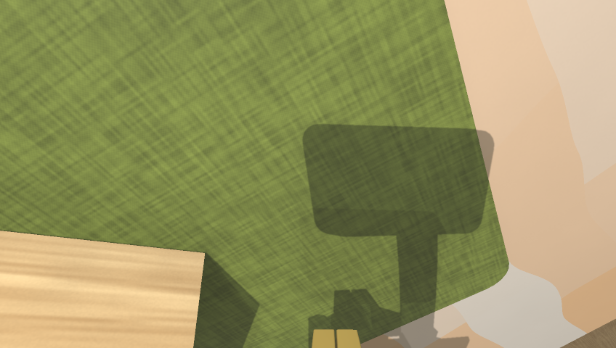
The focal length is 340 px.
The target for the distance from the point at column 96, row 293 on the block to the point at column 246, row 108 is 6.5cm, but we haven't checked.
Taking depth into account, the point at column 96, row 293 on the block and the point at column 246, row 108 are 7.1cm apart.
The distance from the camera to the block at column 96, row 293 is 10.1cm.
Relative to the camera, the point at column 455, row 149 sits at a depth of 12cm.
